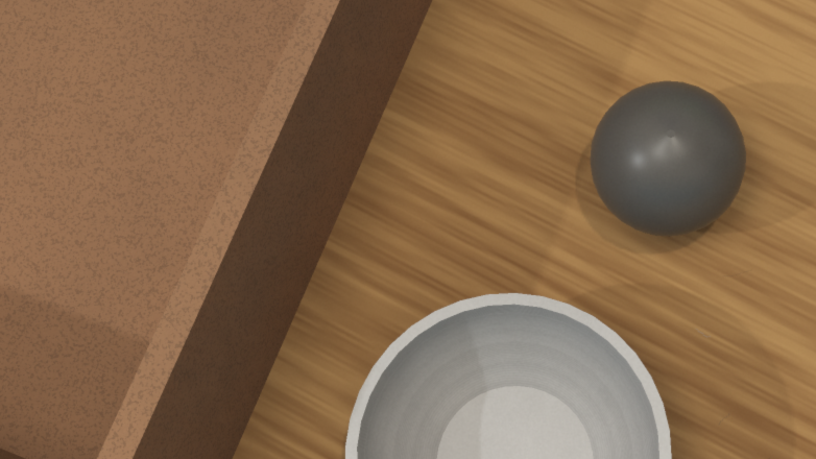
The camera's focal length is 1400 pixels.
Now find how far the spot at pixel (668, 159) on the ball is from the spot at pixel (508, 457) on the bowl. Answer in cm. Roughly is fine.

9 centimetres.

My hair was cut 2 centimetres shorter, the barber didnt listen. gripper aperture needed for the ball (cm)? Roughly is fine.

4 centimetres.

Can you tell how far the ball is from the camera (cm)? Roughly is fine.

37 centimetres.

